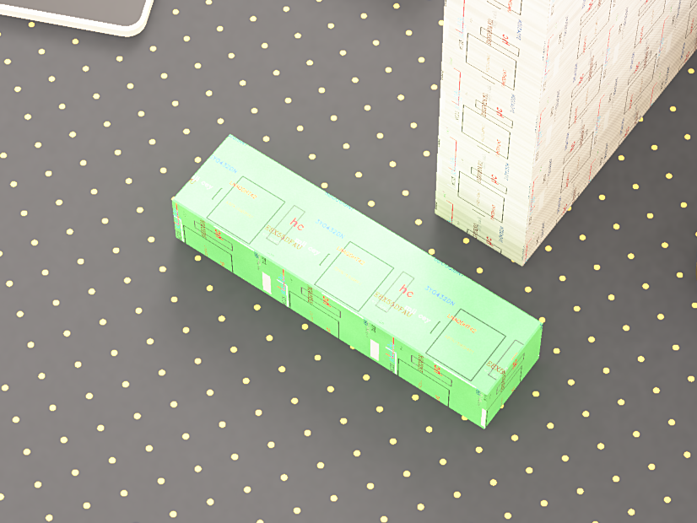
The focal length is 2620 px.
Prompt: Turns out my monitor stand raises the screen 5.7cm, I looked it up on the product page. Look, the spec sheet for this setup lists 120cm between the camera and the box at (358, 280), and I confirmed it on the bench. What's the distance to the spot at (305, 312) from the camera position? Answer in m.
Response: ~1.225 m

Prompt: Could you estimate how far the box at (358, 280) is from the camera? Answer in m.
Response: 1.2 m

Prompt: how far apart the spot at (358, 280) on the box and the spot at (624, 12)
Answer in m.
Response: ~0.172 m

